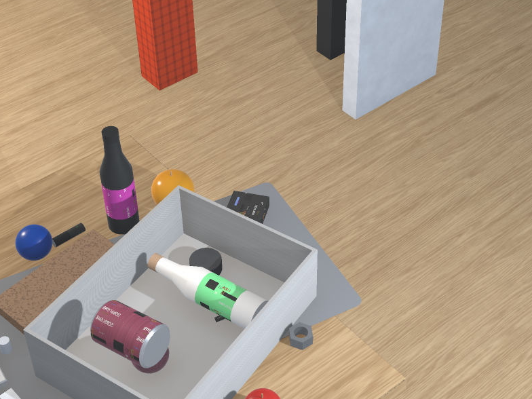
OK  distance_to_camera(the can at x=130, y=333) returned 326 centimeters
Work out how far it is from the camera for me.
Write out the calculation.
Depth = 326.0 cm (your figure)
So the depth is 326.0 cm.
